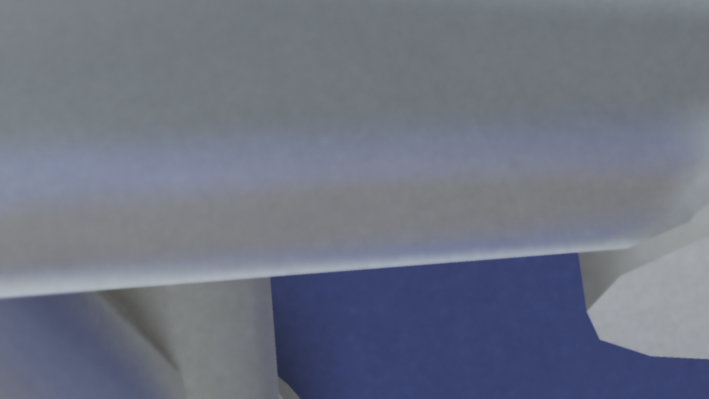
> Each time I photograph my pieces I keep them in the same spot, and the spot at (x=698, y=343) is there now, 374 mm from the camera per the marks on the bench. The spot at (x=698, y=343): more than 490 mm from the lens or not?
No.
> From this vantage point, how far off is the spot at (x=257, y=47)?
That's 232 mm.
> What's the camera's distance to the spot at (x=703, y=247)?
That's 319 mm.
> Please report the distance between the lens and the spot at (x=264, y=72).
That's 233 mm.
